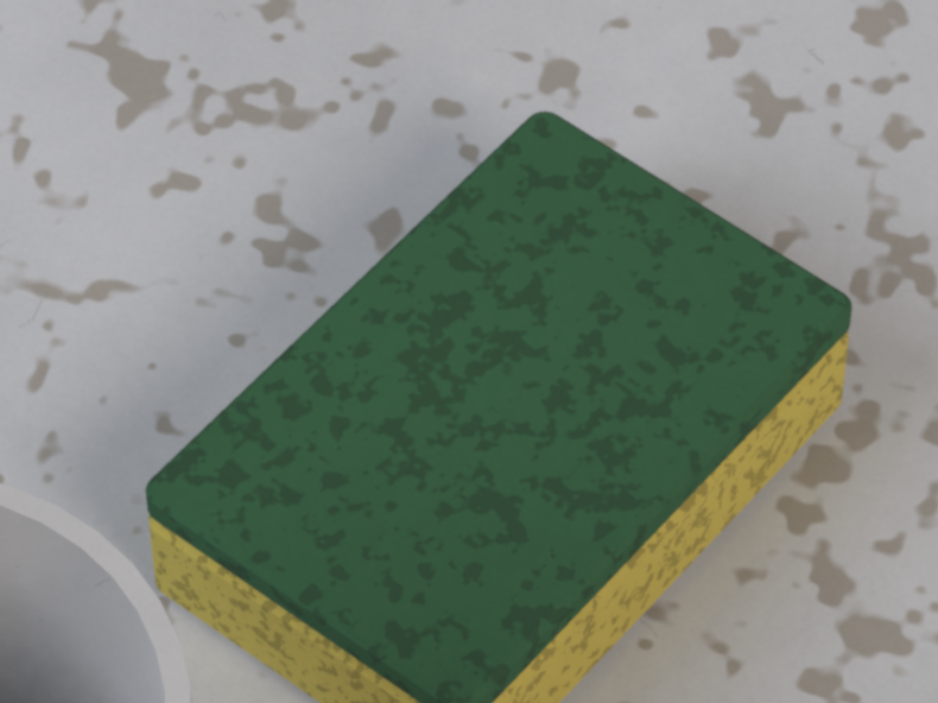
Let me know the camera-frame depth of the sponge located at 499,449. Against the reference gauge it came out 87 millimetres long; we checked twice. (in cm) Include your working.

Real span = 8.7 cm (as stated)
Edges: (277, 673), (713, 212)
Span in the image = √((713 − 277)² + (673 − 212)²) = 635 px
Focal length ≈ 4530 px
Distance = focal length × real span ÷ span in the image = 4530 × 8.7 ÷ 635 = 62.1 cm
